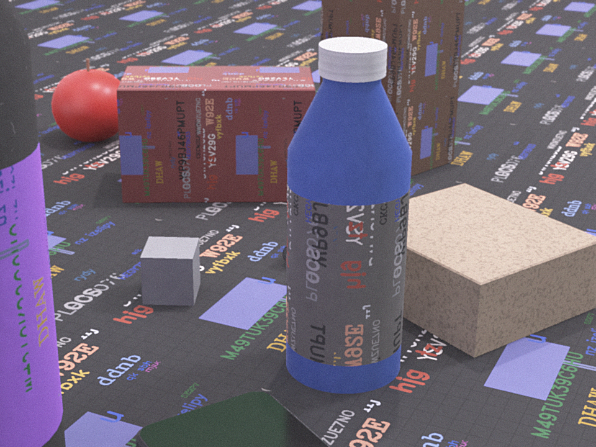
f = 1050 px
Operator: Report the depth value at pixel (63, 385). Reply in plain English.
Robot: The depth of pixel (63, 385) is 20 inches.
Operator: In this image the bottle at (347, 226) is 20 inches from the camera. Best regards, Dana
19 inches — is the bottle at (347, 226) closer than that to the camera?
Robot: No.
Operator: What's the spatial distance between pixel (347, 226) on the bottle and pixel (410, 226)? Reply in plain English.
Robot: Between pixel (347, 226) on the bottle and pixel (410, 226), the distance is 5 inches.
